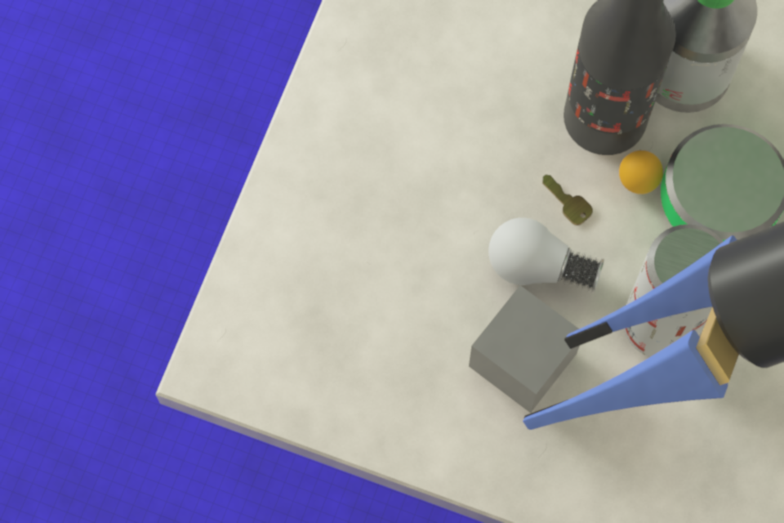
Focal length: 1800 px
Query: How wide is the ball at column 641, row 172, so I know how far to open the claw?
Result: 3 cm.
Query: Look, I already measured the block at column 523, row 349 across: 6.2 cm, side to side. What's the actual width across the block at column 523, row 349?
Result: 6.2 cm.
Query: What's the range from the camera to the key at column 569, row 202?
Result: 135.2 cm.
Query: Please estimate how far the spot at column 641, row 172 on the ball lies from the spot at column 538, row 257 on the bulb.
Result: 10.6 cm.
